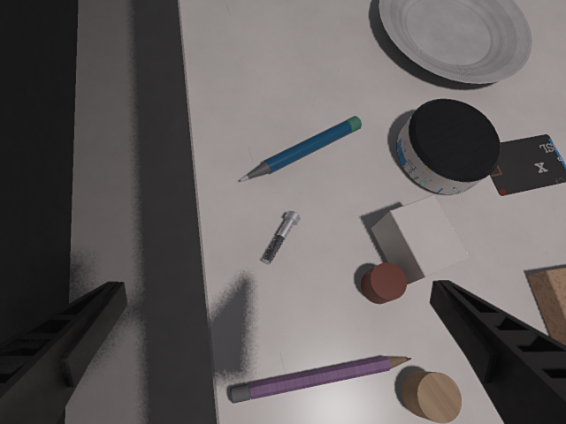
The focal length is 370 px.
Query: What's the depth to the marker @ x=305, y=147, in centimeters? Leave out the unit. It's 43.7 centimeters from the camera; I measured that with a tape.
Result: 43.7
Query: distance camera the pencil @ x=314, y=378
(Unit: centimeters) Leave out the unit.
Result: 35.1
